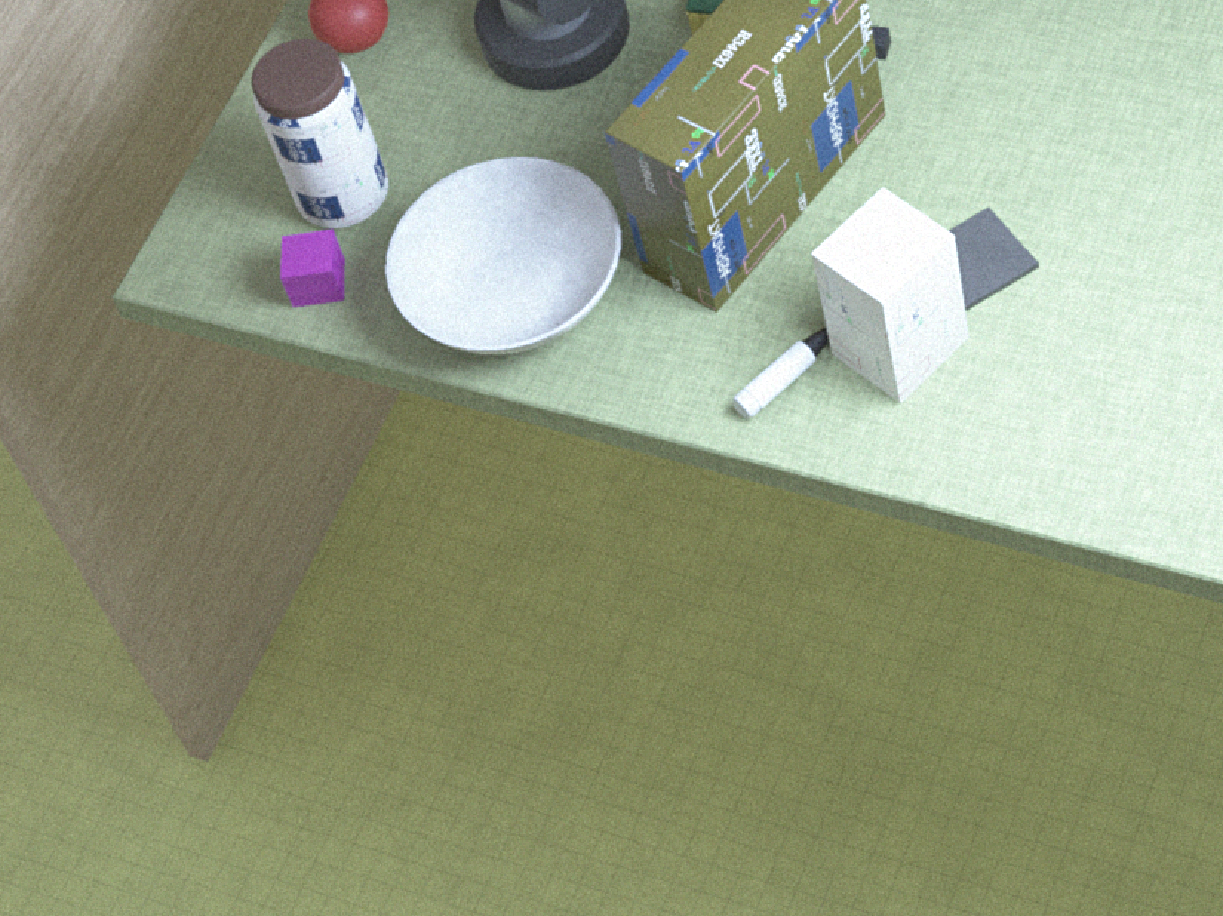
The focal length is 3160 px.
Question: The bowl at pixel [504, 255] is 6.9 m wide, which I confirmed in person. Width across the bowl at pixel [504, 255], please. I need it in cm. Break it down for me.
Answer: 6.9 m can't be right, so I'll go by the picture.
Depth ≈ 227.7 cm
Endpoints: (387, 255), (617, 255)
Size in pixels = 617 - 387 = 230 px
Real size = depth × size in pixels / focal length = 227.7 × 230 / 3160 = 16.6 cm
